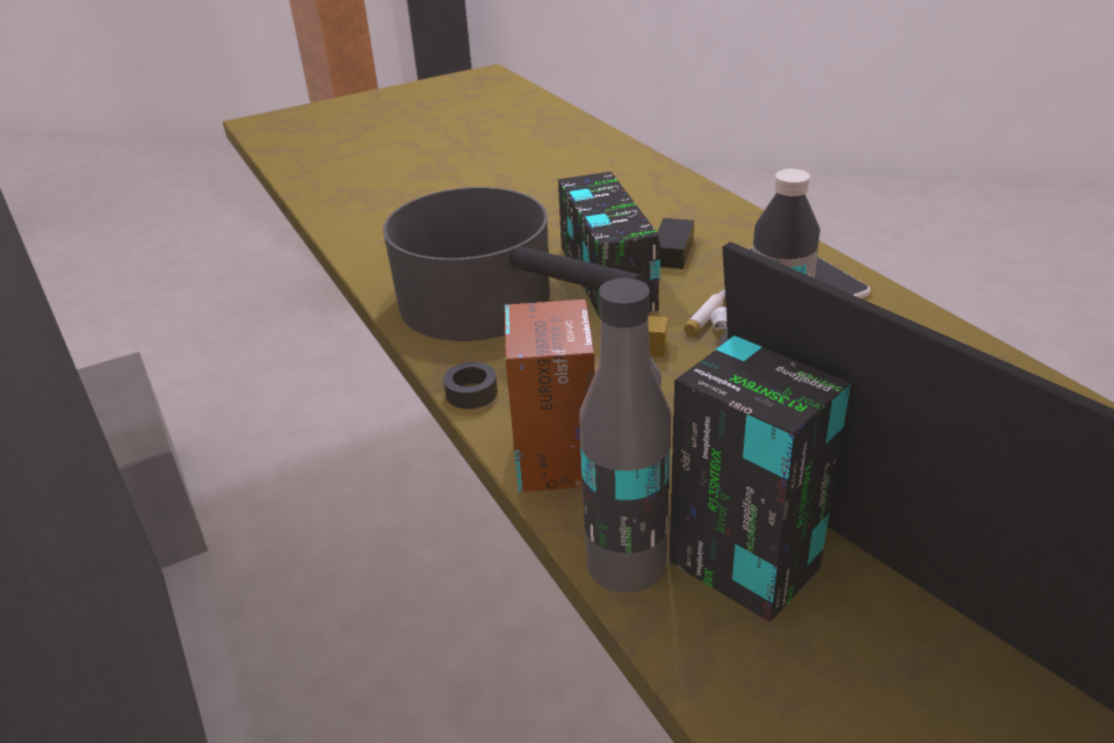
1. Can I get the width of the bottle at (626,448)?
roughly 5.7 cm
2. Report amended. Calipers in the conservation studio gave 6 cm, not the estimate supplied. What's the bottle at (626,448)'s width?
6 cm
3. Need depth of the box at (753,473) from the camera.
roughly 60.2 cm
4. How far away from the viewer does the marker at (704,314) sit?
roughly 98.1 cm
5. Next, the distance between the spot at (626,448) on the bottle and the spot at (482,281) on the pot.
roughly 38.4 cm
